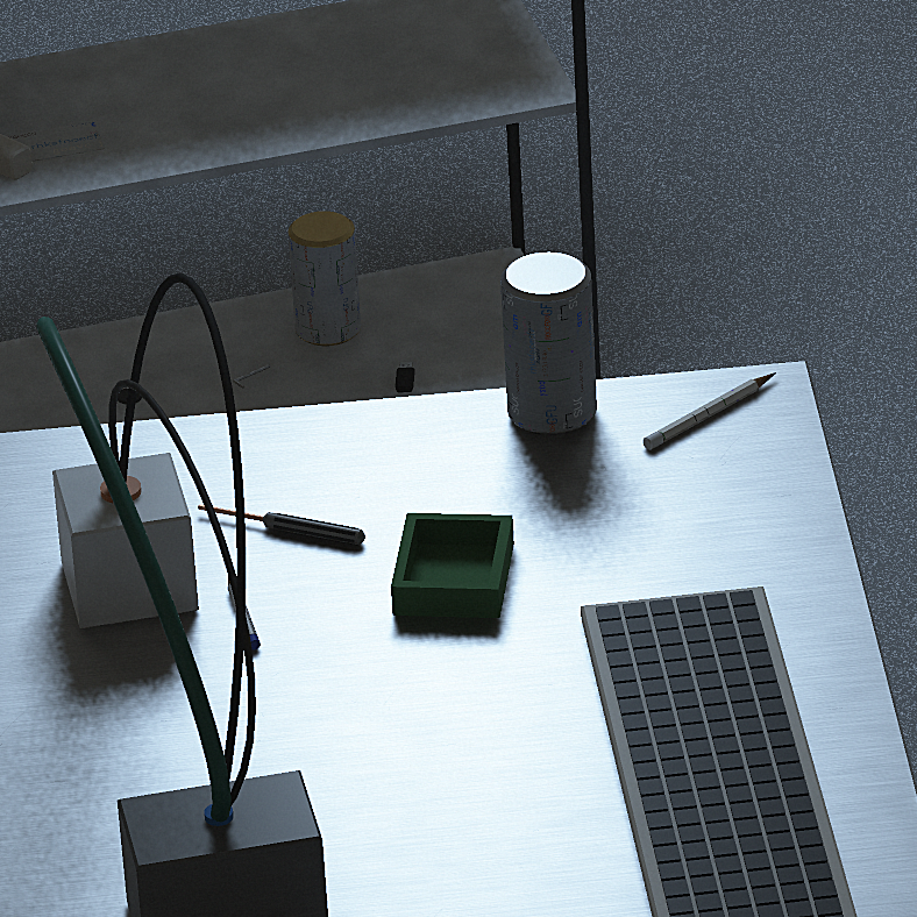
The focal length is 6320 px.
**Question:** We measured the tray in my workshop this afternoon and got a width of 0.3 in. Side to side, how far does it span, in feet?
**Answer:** 0.3 in can't be right. It looks like about 0.3 ft.

